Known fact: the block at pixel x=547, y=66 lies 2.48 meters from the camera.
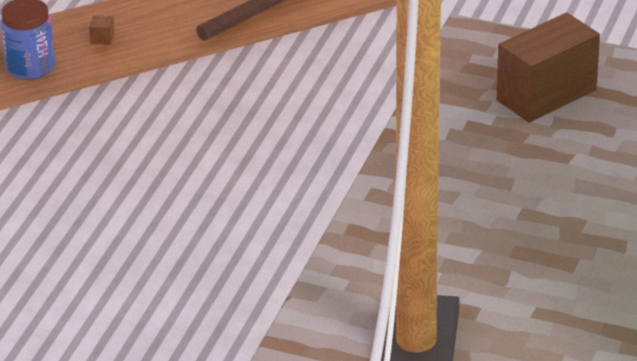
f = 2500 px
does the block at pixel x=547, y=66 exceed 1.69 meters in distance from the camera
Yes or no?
yes
